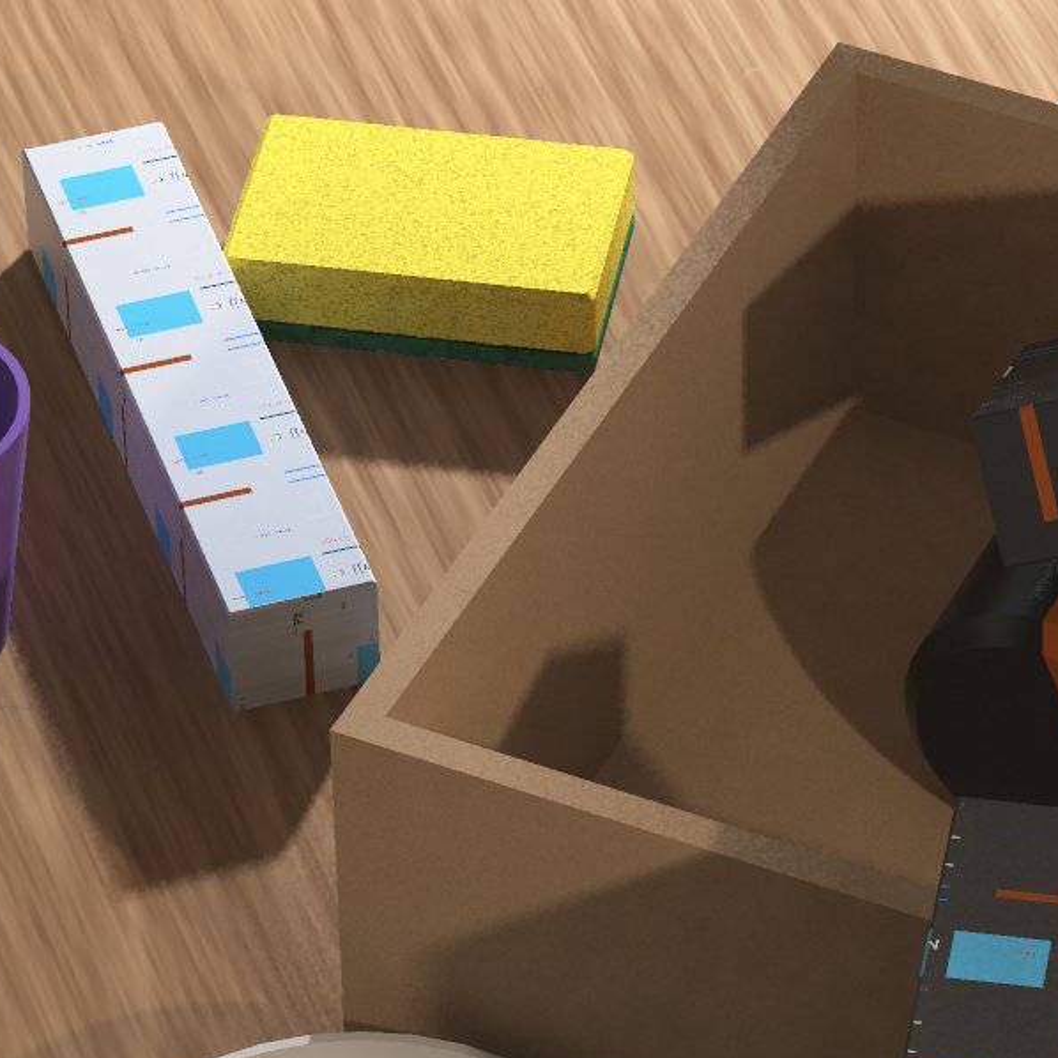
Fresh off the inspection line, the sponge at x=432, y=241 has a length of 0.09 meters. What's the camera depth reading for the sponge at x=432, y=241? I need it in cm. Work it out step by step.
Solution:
True size ≈ 9.0 cm (as stated)
Edge pixels: (233, 223), (624, 263)
Size in the image = √((624 − 233)² + (263 − 223)²) = 393 px
Focal length ≈ 8150 px
Depth = focal length × true size ÷ size in the image = 8150 × 9.0 ÷ 393 = 186.6 cm
